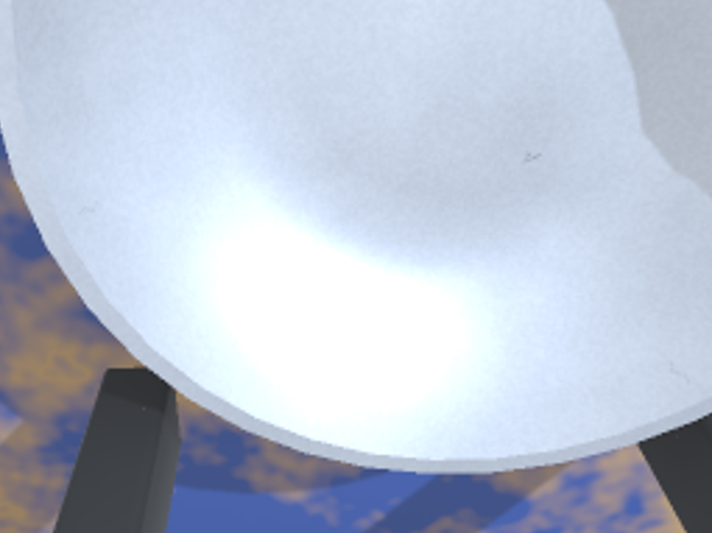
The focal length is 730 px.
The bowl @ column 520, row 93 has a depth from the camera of 109 mm.
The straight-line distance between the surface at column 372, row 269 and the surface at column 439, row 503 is 68 mm.
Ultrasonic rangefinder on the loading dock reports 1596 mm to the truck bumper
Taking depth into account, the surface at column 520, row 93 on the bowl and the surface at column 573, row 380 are 44 mm apart.
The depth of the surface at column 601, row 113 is 112 mm.
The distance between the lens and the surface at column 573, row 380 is 117 mm.
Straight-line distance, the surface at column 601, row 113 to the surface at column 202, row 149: 58 mm.
